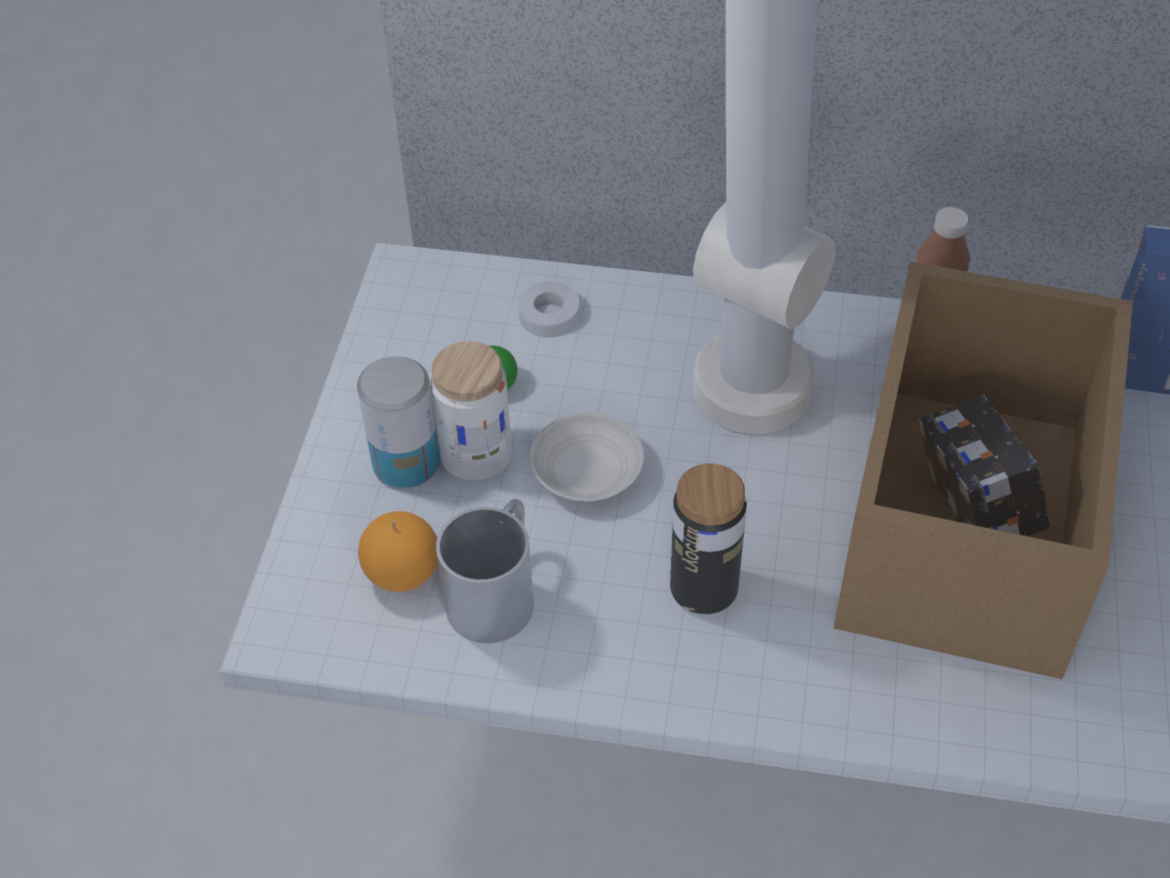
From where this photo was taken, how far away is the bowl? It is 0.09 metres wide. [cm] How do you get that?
True size ~ 9.0 cm, as given
Endpoints: (530, 456), (643, 456)
Size in the image = 643 - 530 = 113 px
Focal length ~ 1590 px
Distance from the camera = focal length * true size / size in the image = 1590 * 9.0 / 113 = 126.6 cm
